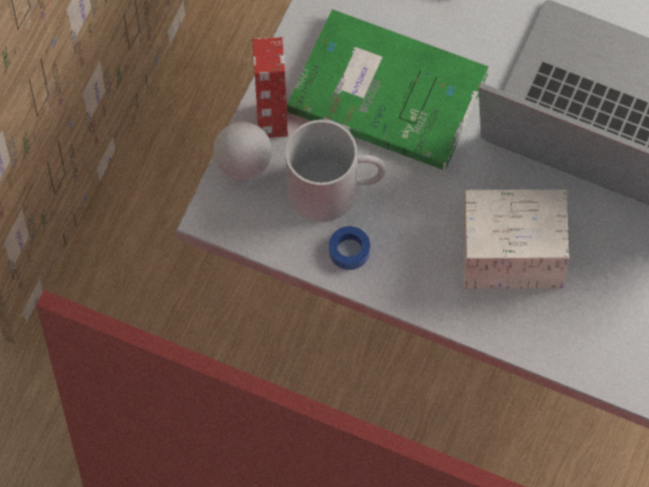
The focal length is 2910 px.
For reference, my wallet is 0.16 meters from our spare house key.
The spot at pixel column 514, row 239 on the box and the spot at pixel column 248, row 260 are 0.35 meters apart.
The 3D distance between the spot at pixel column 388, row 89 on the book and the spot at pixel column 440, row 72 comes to 0.07 meters.
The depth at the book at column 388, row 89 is 3.79 meters.
